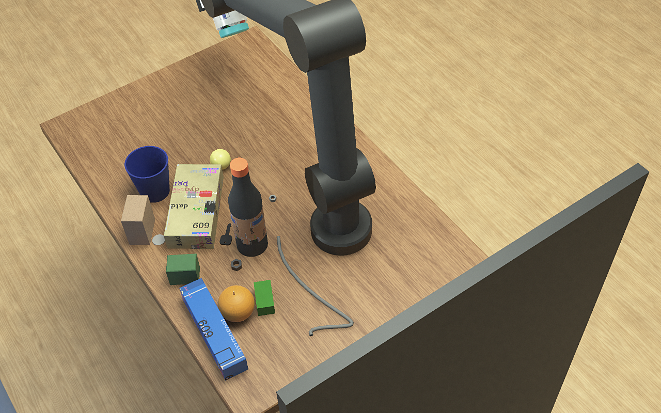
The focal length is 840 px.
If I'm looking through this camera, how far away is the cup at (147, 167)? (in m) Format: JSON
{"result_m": 1.69}
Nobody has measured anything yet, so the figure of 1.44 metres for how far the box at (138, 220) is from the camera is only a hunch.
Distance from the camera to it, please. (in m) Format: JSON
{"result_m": 1.56}
